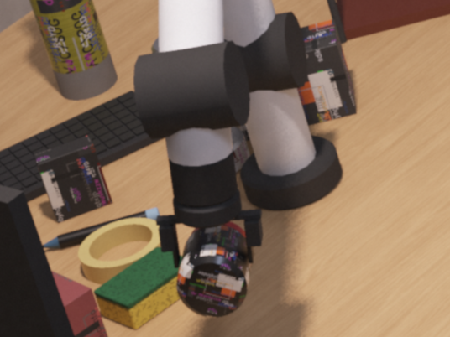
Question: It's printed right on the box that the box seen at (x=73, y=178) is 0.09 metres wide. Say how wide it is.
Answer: Using the given value, 0.09 metres.

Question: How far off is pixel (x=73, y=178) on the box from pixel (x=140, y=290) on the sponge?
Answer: Straight line: 0.36 metres.

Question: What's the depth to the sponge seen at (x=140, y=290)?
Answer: Depth: 4.4 metres.

